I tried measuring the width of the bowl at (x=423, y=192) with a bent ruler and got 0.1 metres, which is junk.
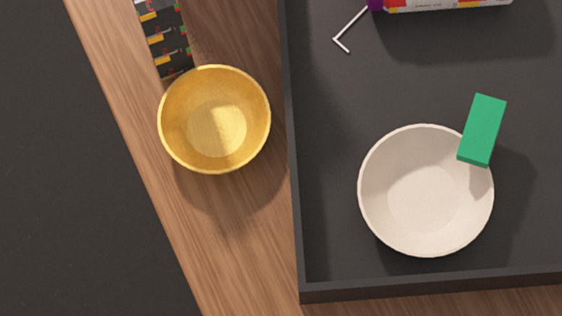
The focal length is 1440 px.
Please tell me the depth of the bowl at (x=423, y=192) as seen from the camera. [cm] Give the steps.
True span ≈ 13.1 cm
Edge pixels: (380, 140), (468, 242)
Span in the image = √((468 − 380)² + (242 − 140)²) = 135 px
Distance from the camera = focal length × true span / span in the image = 1440 × 13.1 / 135 = 139.7 cm
